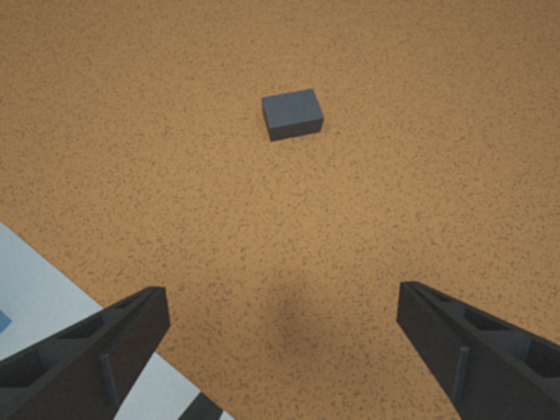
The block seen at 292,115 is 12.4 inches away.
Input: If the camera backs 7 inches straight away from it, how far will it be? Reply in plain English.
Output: That would be 19.4 inches.
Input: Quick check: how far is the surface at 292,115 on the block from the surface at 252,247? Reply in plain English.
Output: Straight line: 6.9 inches.
